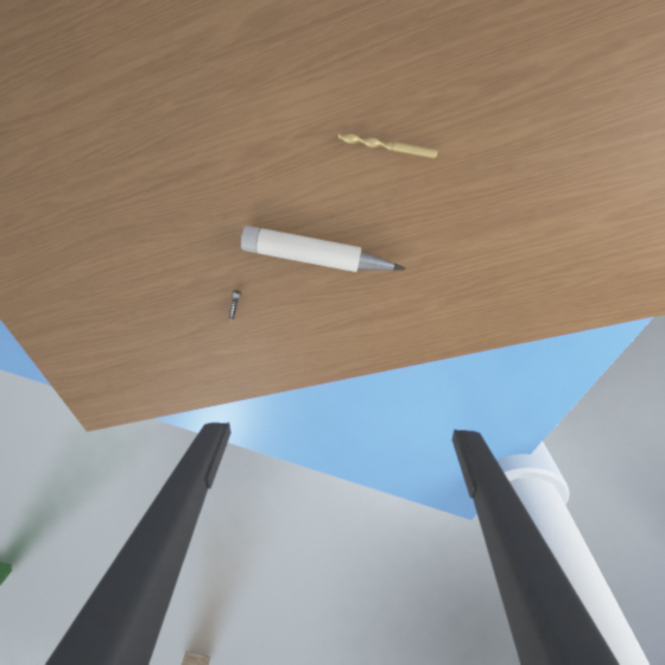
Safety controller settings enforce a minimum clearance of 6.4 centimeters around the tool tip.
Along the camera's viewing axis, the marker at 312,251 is 28.2 centimeters out.
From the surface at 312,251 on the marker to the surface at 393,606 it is 238.5 centimeters.
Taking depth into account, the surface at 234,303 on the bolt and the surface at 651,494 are 195.7 centimeters apart.
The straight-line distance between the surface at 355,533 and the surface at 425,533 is 32.3 centimeters.
